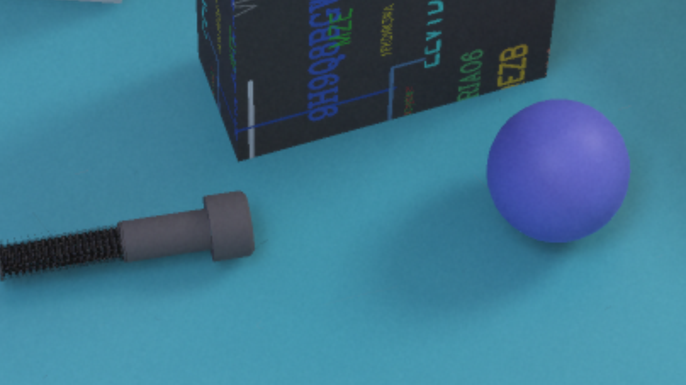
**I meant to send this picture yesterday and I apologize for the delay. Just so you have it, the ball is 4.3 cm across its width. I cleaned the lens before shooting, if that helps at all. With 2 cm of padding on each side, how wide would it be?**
It works out to 8.3 cm.

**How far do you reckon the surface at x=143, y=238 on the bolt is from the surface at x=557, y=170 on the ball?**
12.7 cm

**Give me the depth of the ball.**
Depth: 95.3 cm.

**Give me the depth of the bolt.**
The depth is 97.2 cm.

